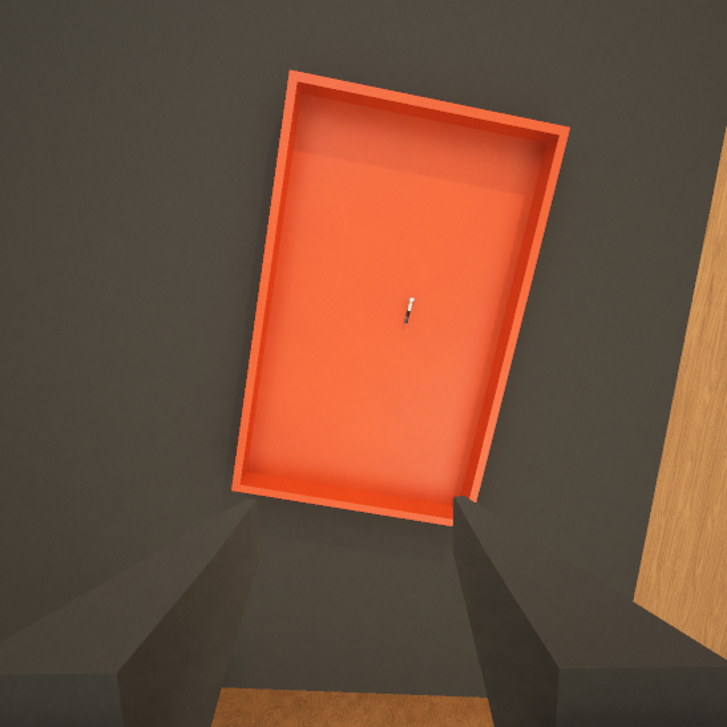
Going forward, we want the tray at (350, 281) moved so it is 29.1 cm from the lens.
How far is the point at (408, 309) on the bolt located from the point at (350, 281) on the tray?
~4.7 cm
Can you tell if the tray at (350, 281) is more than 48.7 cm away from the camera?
No
